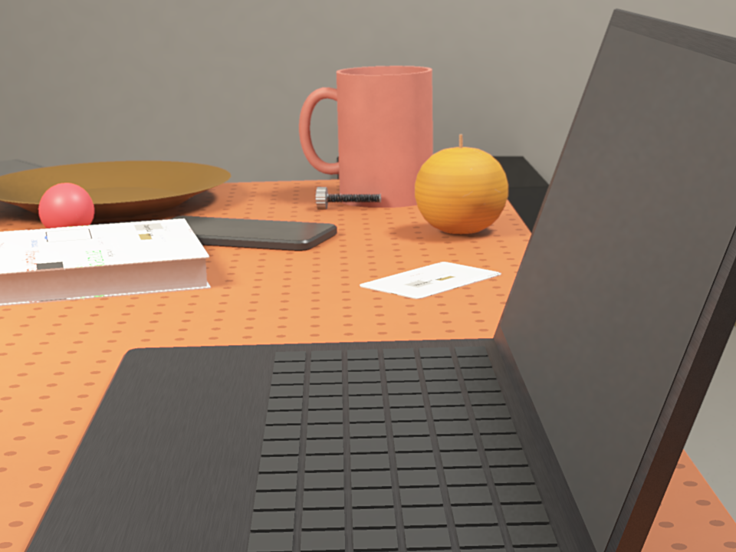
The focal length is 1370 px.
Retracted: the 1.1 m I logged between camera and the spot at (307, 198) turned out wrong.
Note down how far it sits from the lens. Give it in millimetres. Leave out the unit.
1221
